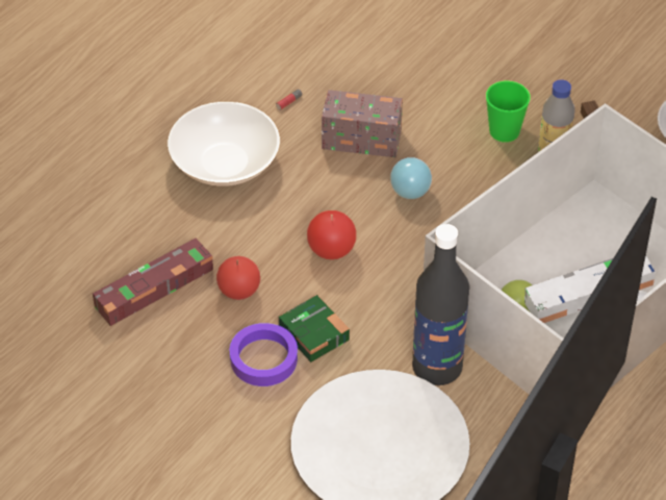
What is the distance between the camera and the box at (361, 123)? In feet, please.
Approximately 9.9 feet.
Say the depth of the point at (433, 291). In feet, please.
Approximately 8.5 feet.
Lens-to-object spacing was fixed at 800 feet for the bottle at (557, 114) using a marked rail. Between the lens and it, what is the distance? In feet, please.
That 800 feet doesn't fit this picture. I'd estimate 9.7 feet.
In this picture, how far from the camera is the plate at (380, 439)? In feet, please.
Approximately 8.8 feet.
